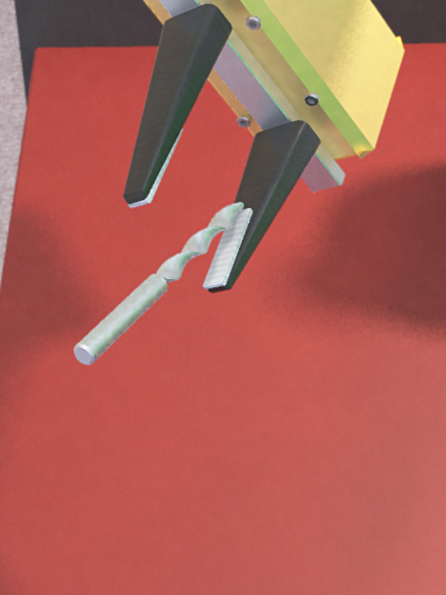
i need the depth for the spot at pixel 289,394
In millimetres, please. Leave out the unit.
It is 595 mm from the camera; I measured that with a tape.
595
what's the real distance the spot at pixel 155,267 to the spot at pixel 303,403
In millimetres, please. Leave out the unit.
119
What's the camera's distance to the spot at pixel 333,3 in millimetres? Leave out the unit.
408
